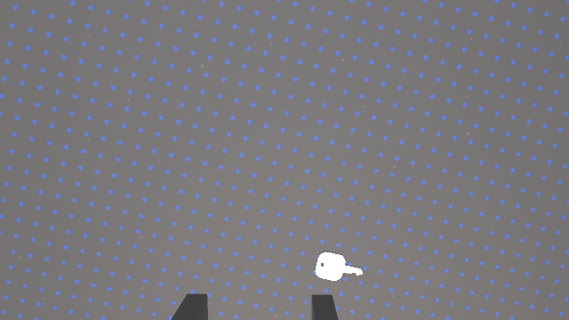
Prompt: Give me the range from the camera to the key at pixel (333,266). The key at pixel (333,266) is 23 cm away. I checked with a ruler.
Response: 23 cm

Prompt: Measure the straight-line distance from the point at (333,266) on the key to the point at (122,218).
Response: roughly 16.1 cm

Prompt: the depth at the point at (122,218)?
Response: roughly 22.6 cm

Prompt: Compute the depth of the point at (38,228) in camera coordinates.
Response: roughly 22.6 cm

